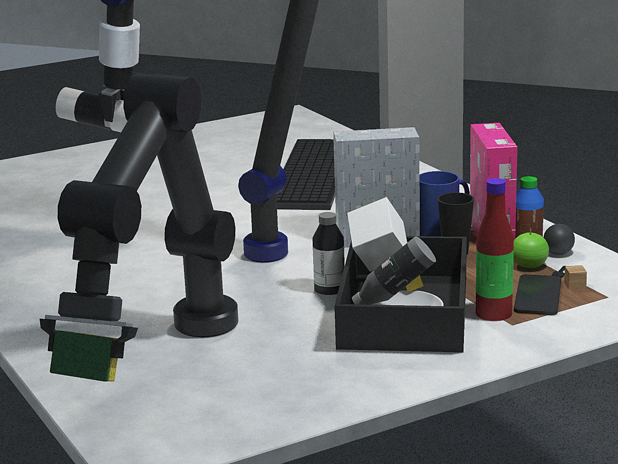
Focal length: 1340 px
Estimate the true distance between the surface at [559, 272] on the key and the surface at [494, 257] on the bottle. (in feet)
Around 0.8 feet, point to point.
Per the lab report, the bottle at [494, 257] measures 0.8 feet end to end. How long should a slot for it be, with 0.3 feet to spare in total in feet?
That would be 1.1 feet.
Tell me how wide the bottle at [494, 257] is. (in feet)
0.2 feet wide.
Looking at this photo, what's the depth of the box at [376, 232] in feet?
It's 7.4 feet away.
